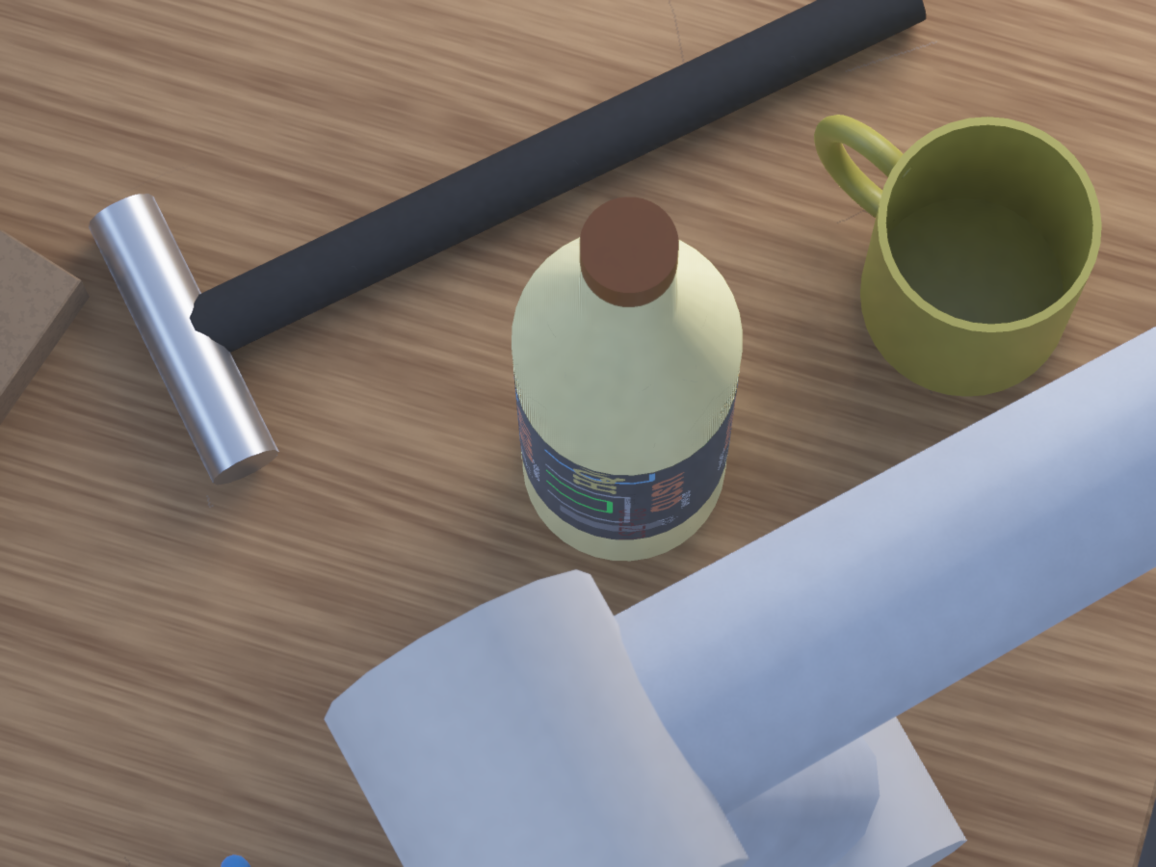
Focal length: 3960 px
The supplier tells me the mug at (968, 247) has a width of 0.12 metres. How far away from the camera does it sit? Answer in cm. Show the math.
Real size ≈ 12.0 cm (your figure)
Opposite edges: (863, 268), (1097, 202)
Size in the image = √((1097 - 863)² + (268 - 202)²) = 243 px
Depth = focal length · real size / size in the image = 3960 · 12.0 / 243 = 195.6 cm
